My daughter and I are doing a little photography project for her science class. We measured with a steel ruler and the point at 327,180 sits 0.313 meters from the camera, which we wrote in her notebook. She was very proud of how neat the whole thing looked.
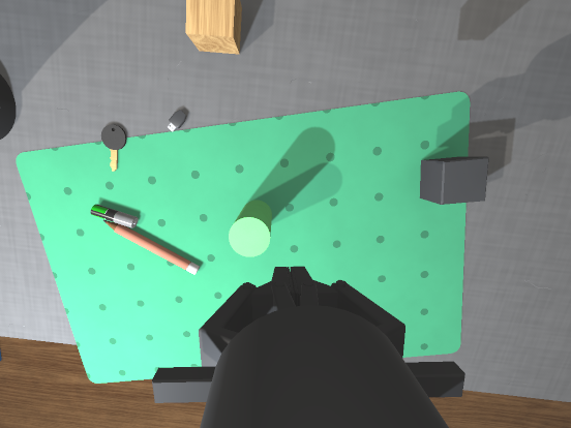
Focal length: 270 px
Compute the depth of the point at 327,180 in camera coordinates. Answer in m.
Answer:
Depth: 0.313 meters.
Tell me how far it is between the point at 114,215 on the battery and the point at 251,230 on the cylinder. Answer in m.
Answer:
0.185 meters
